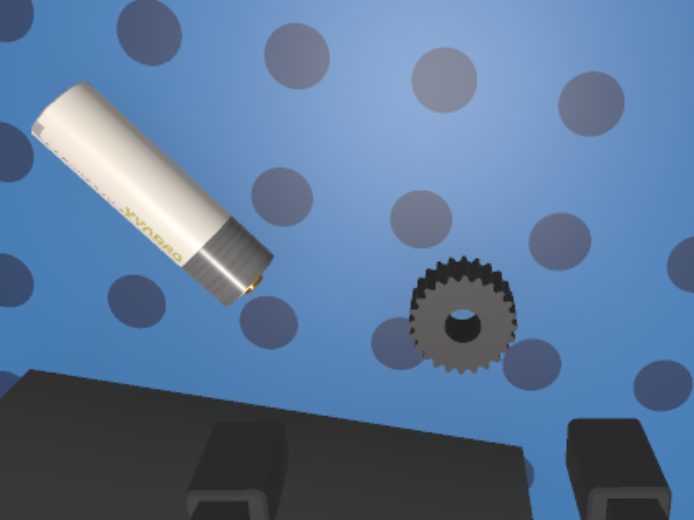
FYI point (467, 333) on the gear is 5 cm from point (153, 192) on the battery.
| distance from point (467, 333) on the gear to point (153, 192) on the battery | 5 cm |
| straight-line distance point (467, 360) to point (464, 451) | 2 cm |
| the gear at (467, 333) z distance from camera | 12 cm |
